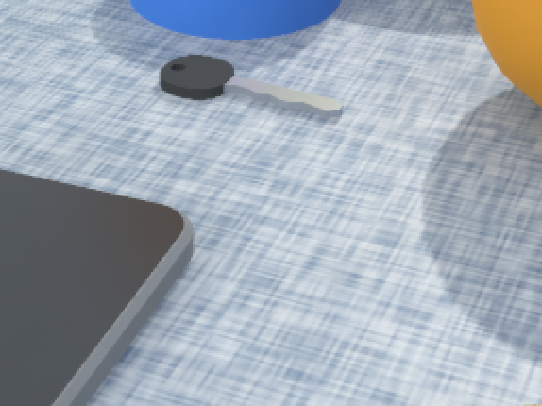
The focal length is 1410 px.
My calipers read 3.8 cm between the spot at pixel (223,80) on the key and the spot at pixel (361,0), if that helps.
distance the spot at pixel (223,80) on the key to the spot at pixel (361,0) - 3.8 cm.
